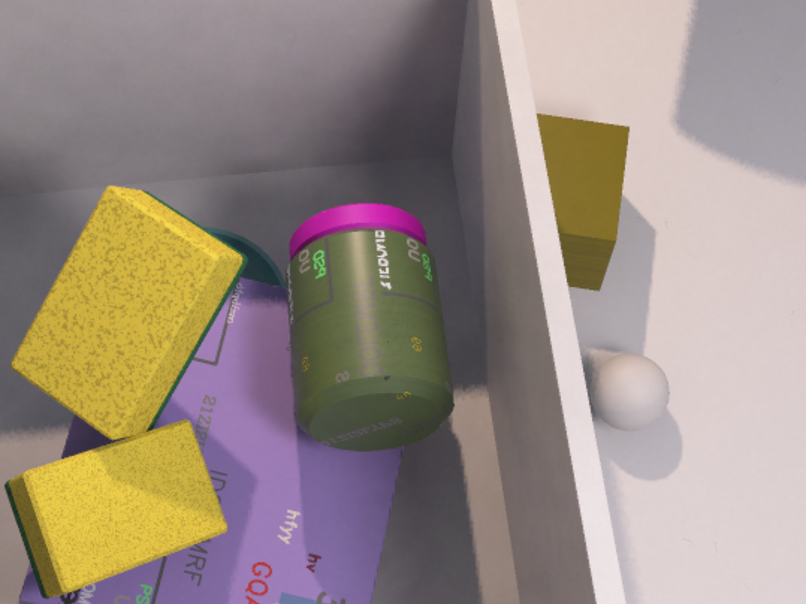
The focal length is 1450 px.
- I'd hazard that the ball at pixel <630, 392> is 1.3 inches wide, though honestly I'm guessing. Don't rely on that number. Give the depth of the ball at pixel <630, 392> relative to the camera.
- Roughly 30.6 inches.
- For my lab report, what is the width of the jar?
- Probably around 3 inches.
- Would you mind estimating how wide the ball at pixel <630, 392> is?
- 1.6 inches
